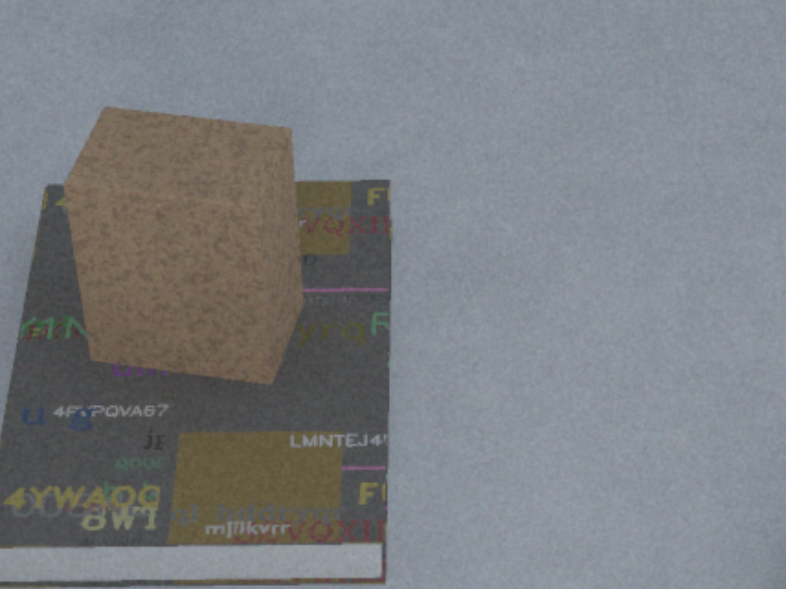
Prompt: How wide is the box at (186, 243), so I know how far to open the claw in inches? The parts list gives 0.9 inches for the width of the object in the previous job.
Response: 3.1

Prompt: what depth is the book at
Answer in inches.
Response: 31.5

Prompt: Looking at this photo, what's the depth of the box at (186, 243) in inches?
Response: 30.7

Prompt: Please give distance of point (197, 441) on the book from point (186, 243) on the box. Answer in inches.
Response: 2.6

